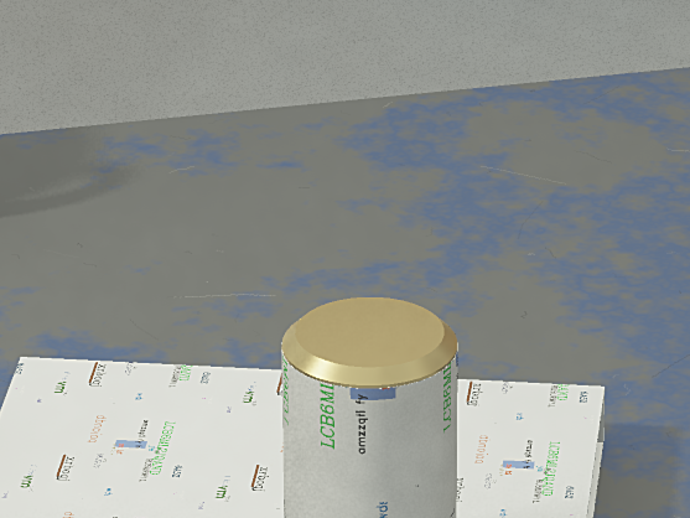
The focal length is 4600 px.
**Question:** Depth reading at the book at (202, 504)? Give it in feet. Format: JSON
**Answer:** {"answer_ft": 5}

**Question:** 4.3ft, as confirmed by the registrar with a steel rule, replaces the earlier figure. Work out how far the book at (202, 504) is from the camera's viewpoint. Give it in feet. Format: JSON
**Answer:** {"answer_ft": 4.3}

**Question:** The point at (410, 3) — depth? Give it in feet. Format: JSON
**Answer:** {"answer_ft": 11.3}

